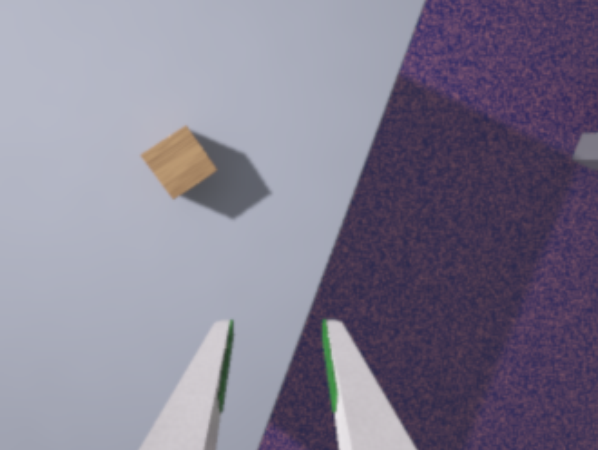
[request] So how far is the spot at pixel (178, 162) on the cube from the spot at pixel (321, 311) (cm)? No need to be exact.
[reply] 110
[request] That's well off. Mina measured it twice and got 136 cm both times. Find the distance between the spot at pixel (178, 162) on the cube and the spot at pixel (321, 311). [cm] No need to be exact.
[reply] 136
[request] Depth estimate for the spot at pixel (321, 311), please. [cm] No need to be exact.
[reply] 162
